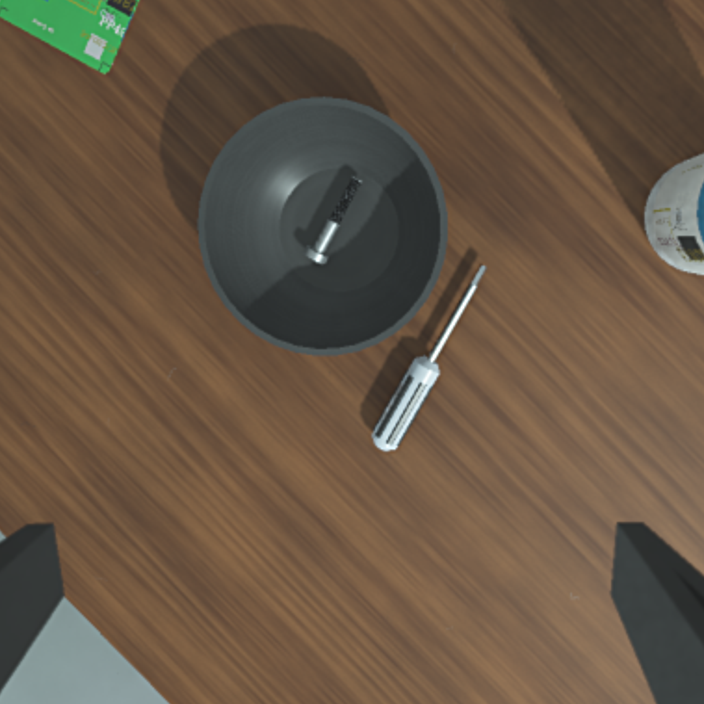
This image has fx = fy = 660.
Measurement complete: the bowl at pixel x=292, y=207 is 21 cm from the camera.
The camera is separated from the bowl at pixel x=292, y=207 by 21 cm.
